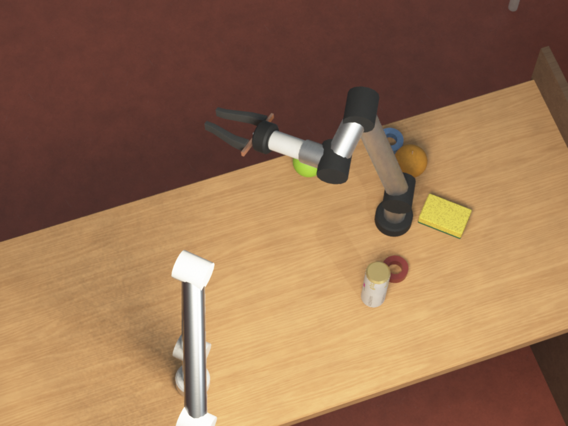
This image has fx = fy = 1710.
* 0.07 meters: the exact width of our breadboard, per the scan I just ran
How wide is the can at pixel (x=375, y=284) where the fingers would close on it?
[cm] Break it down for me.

Depth ≈ 362.1 cm
Opposite edges: (363, 281), (387, 287)
Size in pixels = √((387 - 363)² + (287 - 281)²) = 25 px
Physical size = depth · size in pixels / focal length = 362.1 · 25 / 1710 = 5.3 cm
